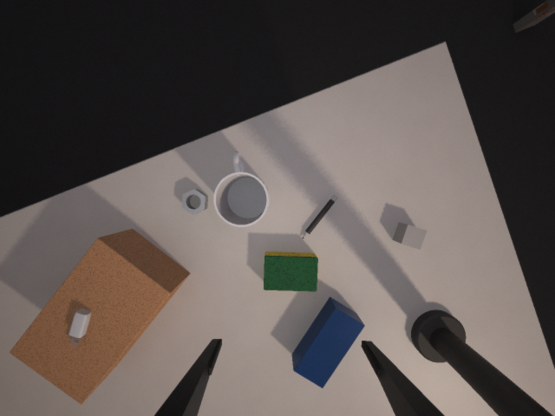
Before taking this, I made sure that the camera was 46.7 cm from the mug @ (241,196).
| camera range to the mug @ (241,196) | 46.7 cm. |
